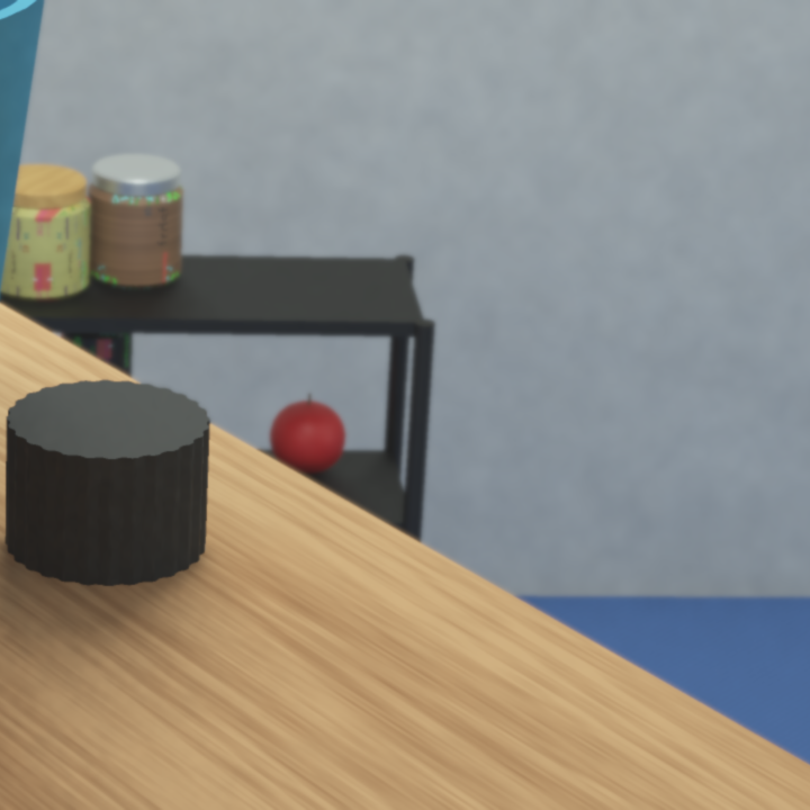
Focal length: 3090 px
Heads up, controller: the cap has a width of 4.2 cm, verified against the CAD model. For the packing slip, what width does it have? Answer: 4.2 cm
